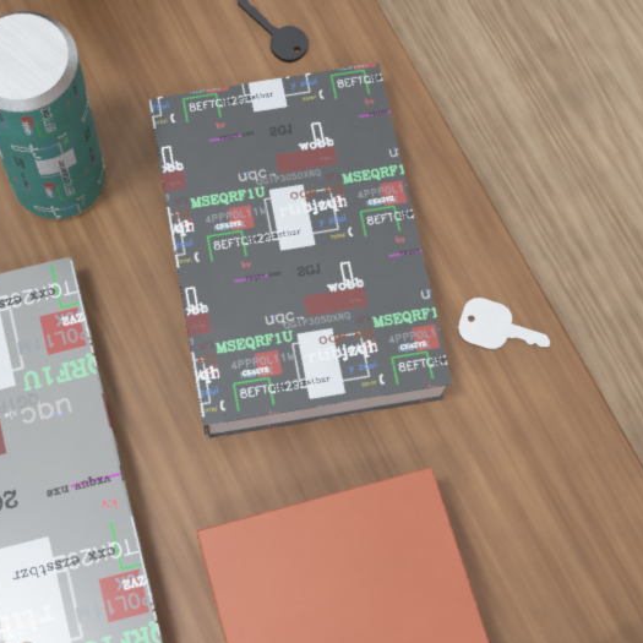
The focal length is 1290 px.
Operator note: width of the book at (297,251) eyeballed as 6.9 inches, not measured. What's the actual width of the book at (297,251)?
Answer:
5 inches
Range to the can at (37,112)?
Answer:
23.7 inches
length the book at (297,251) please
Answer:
7.4 inches
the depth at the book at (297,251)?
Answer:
26.9 inches
